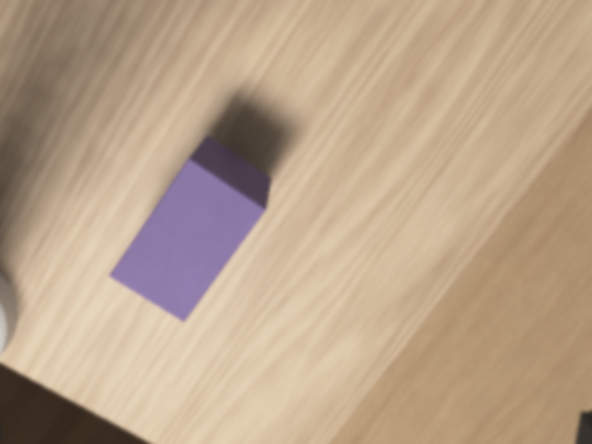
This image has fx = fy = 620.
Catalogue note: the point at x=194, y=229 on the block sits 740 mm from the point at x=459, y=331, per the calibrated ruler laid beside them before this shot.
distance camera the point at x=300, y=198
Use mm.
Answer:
about 326 mm
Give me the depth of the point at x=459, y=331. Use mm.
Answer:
about 935 mm
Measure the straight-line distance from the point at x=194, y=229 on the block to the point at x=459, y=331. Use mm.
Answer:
740 mm
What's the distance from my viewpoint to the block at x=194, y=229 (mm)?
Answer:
about 275 mm
